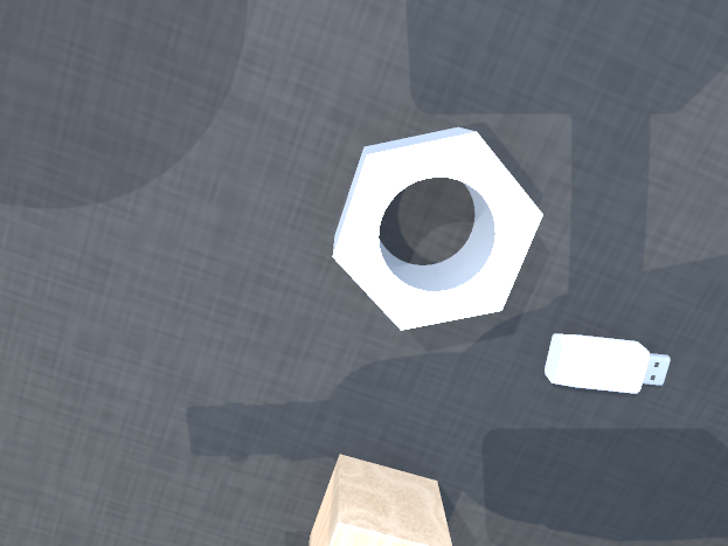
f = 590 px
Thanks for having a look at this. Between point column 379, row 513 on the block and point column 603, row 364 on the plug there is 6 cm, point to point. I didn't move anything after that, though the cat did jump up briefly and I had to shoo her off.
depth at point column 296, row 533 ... 15 cm
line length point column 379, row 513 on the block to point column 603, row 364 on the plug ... 6 cm
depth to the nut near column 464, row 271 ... 12 cm
